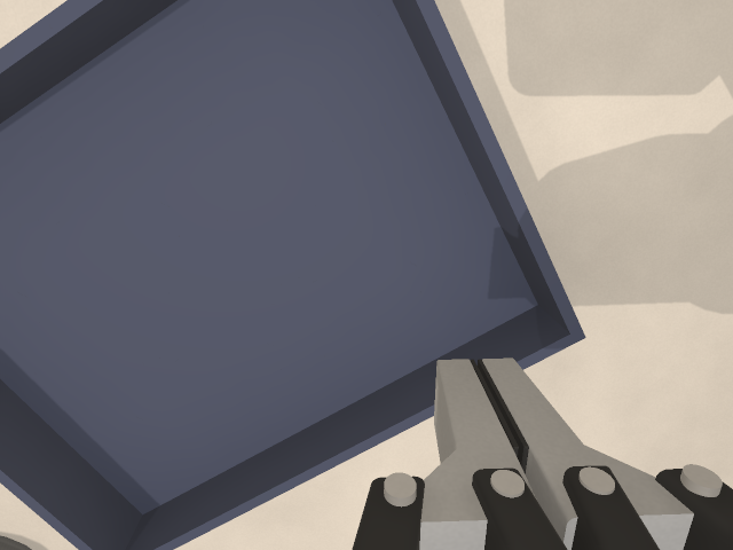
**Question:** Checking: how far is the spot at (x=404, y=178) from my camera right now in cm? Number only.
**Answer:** 14.4

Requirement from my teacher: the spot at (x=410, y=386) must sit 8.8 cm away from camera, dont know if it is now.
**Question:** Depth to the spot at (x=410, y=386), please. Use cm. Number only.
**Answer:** 16.2

